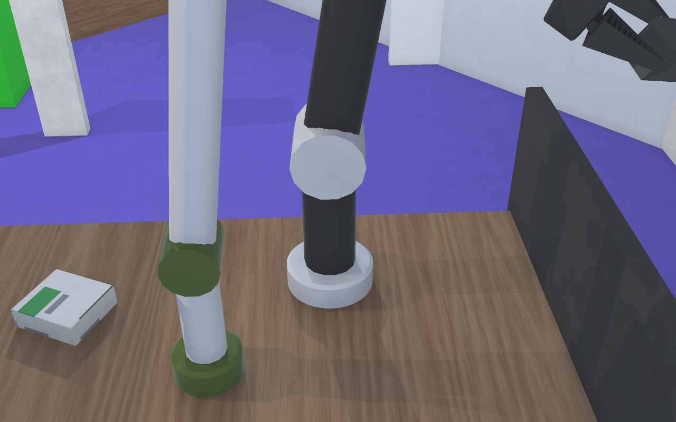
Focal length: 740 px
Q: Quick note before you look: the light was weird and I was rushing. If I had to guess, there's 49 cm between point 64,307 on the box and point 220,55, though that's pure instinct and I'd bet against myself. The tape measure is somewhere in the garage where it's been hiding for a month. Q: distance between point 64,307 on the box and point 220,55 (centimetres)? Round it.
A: ~39 cm
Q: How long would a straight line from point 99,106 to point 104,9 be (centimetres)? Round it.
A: ~78 cm
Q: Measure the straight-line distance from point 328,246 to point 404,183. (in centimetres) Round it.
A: ~158 cm
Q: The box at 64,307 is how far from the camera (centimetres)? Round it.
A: ~81 cm
